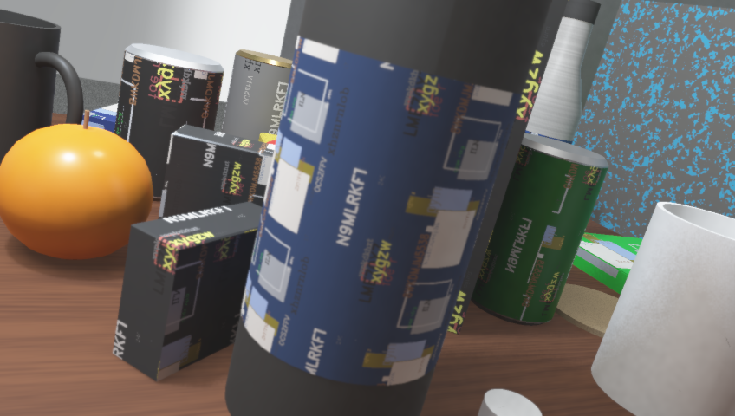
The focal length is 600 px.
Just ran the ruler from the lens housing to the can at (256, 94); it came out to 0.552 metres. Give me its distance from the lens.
It's 0.552 metres away.
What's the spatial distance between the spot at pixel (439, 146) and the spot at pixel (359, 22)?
It comes to 0.041 metres.
